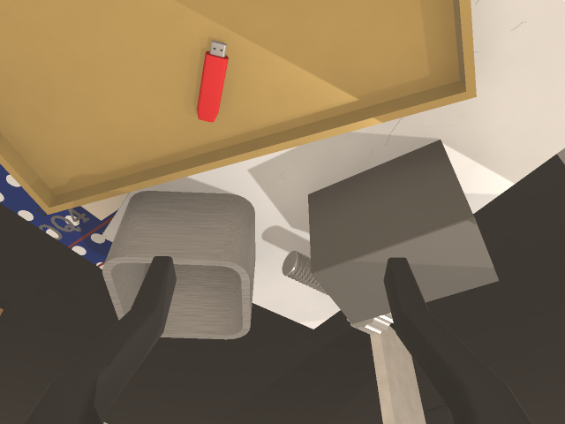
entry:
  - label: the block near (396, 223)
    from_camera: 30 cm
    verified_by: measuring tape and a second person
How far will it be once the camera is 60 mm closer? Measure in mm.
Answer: 240 mm
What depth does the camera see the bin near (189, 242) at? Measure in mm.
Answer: 330 mm
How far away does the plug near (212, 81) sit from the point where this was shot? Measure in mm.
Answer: 295 mm
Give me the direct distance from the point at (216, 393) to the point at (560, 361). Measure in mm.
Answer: 1738 mm
